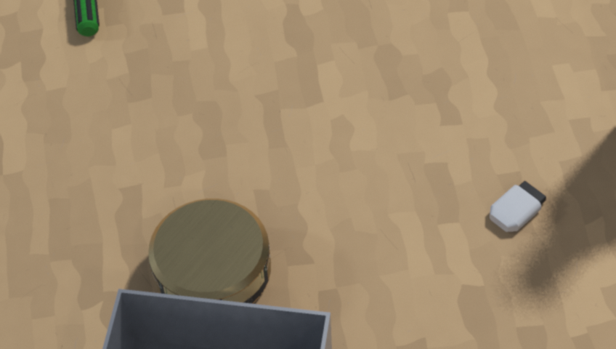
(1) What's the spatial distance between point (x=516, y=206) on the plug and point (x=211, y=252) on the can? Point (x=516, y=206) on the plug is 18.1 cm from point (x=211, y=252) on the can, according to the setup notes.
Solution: 18.1 cm
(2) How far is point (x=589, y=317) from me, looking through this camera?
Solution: 75 cm
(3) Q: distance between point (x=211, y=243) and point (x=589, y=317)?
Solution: 21.5 cm
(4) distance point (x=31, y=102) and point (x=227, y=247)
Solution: 18.7 cm
